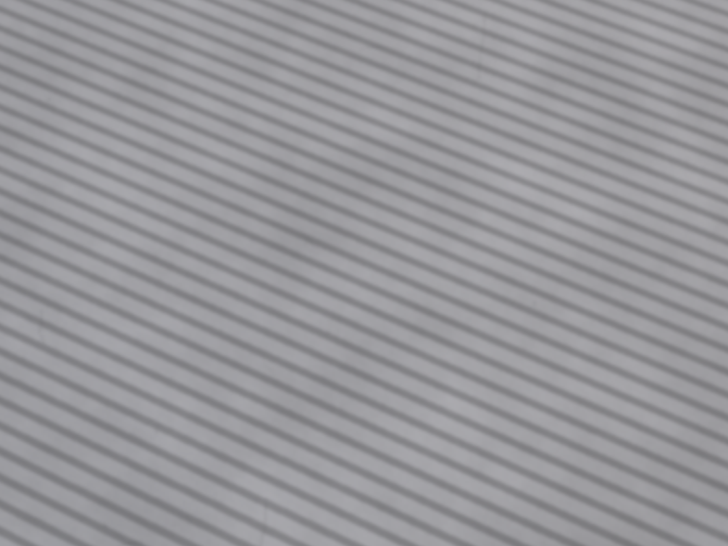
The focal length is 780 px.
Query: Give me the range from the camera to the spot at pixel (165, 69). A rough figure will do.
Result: ~14 in
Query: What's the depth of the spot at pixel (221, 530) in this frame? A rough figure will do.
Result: ~12 in
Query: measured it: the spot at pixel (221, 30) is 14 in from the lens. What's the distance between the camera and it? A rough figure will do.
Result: 14 in
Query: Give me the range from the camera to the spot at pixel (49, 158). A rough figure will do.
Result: ~13 in
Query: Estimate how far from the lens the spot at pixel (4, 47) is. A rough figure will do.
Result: ~14 in
